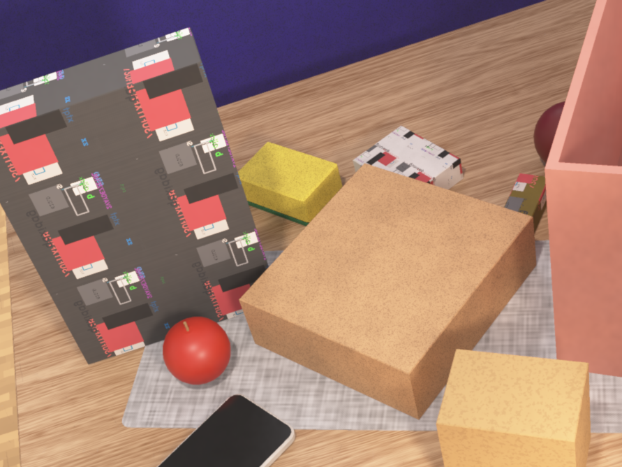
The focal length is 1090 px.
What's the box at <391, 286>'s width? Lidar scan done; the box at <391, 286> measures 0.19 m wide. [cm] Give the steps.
Actual size ≈ 19.0 cm (from the question)
So the width is 19.0 cm.
